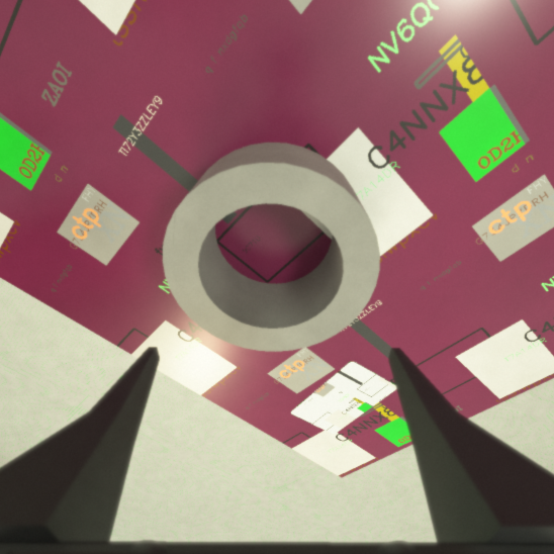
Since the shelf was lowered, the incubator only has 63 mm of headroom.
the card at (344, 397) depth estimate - 296 mm.
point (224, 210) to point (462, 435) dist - 125 mm.
